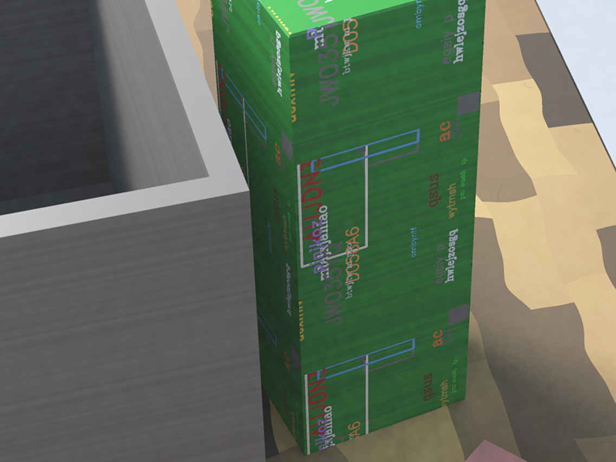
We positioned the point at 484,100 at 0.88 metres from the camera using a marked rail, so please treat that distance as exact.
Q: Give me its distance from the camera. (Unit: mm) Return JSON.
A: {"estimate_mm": 880}
